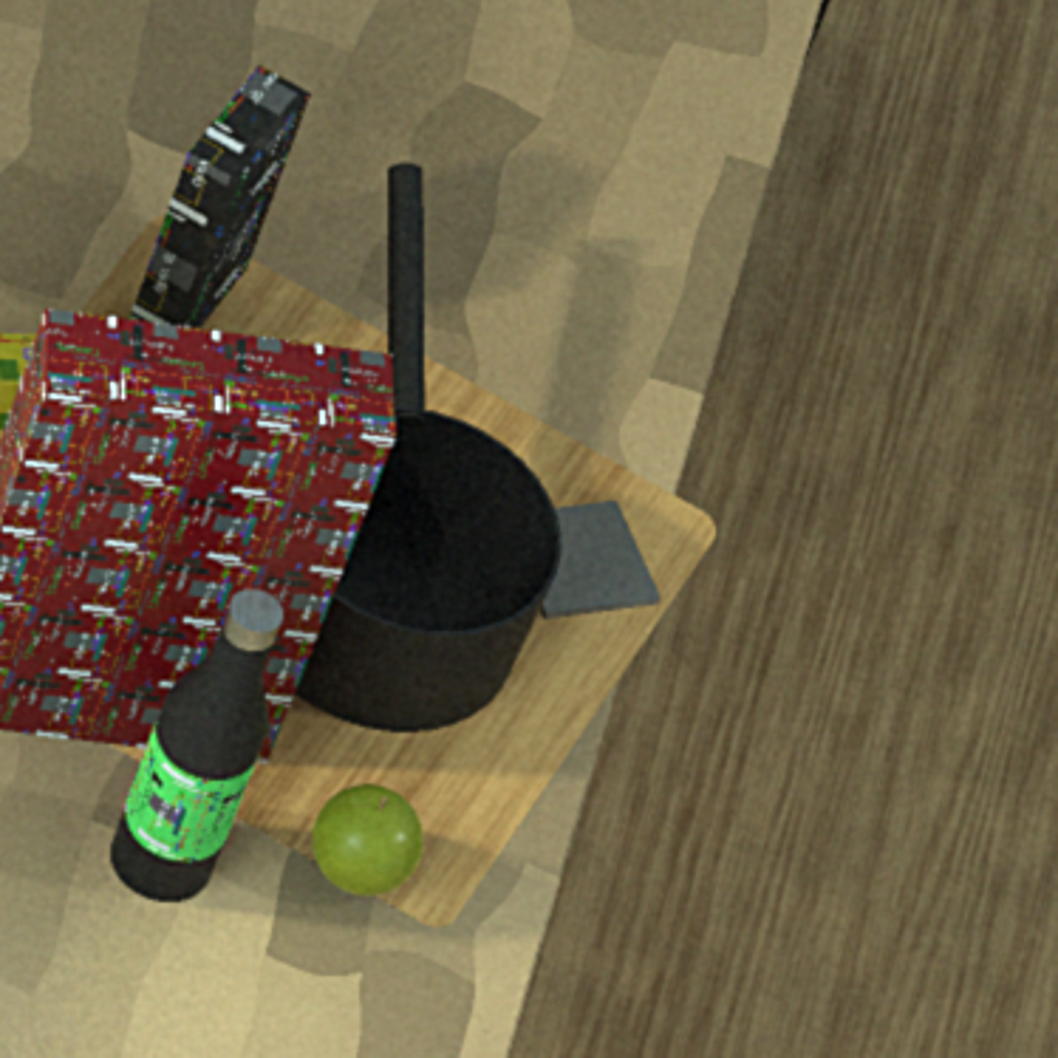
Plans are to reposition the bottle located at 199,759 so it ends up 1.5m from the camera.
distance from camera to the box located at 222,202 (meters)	5.5
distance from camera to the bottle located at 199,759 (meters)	5.3
